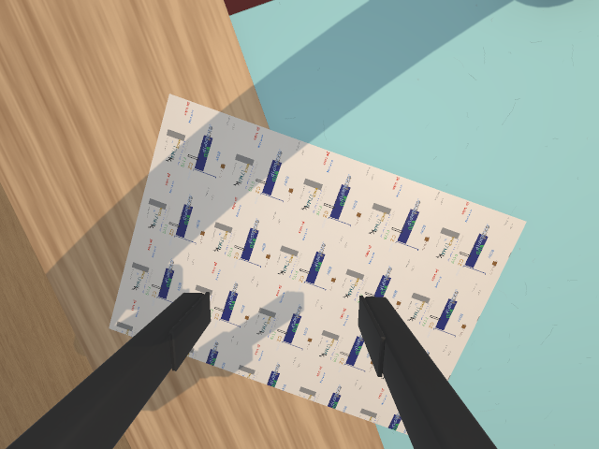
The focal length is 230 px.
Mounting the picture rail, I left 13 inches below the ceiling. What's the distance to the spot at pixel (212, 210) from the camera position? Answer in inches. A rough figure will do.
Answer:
8 inches
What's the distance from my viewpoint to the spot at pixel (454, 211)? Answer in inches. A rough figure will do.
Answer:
7 inches
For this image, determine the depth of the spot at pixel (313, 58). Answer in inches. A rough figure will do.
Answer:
7 inches
